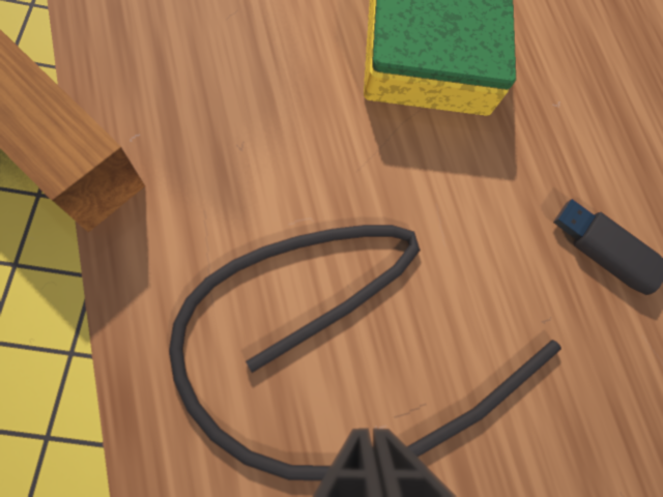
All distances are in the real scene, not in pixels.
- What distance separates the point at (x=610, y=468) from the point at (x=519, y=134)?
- approximately 13.8 cm
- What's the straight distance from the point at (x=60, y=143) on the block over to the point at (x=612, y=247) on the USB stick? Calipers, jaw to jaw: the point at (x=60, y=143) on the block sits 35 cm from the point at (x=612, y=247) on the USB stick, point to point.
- 35 cm
